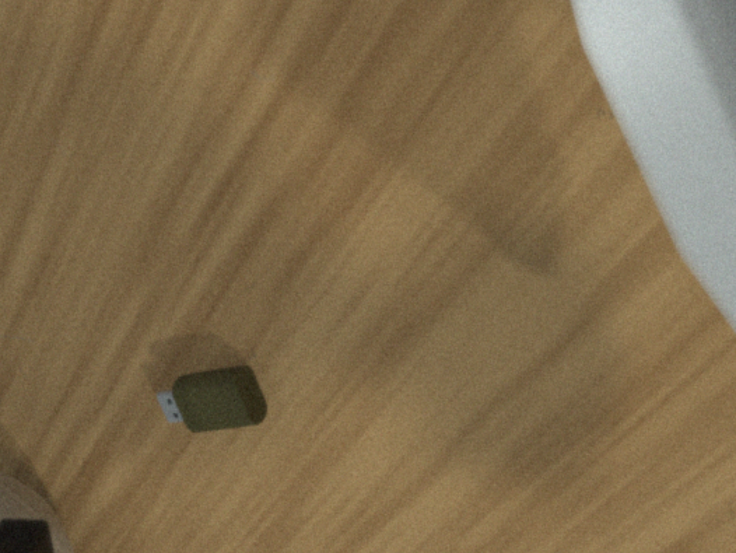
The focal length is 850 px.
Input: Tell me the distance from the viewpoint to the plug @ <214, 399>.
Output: roughly 0.185m
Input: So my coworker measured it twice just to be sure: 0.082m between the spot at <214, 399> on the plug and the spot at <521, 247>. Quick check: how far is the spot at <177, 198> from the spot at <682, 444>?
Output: roughly 0.119m
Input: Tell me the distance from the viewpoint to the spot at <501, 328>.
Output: roughly 0.173m
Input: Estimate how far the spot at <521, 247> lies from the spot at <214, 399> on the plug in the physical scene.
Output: 0.082m
